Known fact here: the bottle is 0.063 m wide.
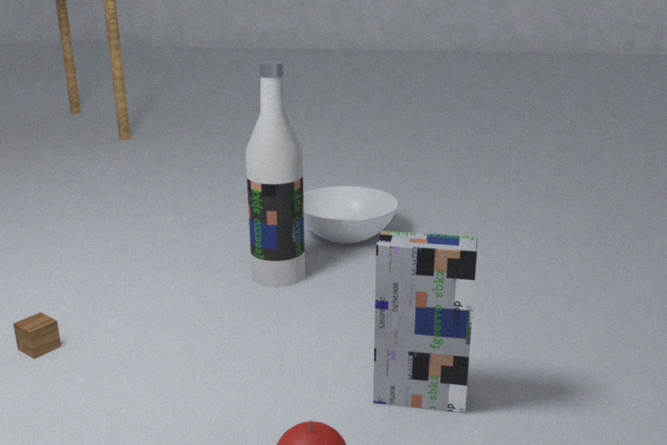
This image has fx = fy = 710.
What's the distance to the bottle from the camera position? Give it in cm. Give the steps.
Real span ≈ 6.3 cm (your figure)
Endpoints: (247, 174), (302, 173)
Span in the image = √((302 - 247)² + (174 - 173)²) = 55 px
Distance = focal length × real span / span in the image = 710 × 6.3 / 55 = 81.3 cm
